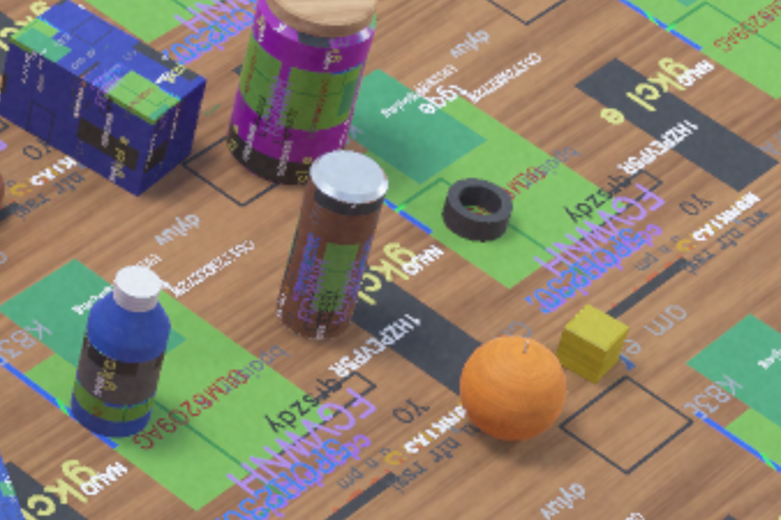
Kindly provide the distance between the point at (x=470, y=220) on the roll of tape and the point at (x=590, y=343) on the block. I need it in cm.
15 cm
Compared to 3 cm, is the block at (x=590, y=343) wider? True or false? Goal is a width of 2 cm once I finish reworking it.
true
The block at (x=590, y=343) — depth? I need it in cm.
264 cm
